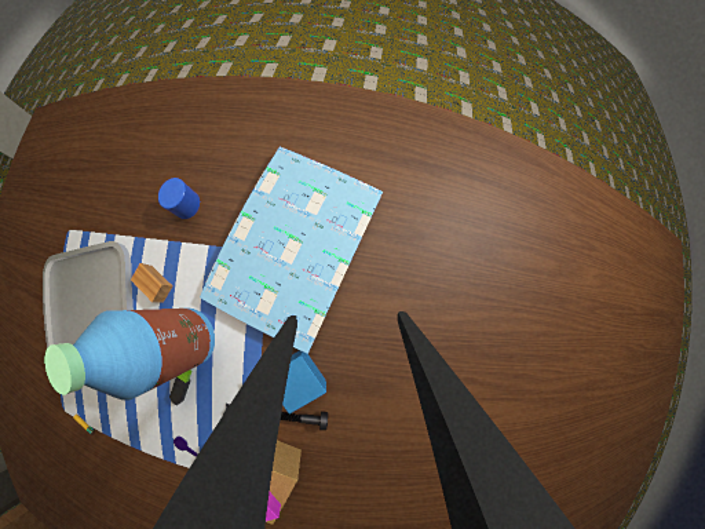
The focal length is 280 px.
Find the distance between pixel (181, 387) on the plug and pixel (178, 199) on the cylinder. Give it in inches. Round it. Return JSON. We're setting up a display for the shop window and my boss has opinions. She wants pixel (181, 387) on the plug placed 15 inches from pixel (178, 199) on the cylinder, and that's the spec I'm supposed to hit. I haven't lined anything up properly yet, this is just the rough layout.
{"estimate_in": 8}
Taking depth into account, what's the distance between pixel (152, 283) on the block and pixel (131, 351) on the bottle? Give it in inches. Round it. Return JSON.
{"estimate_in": 6}
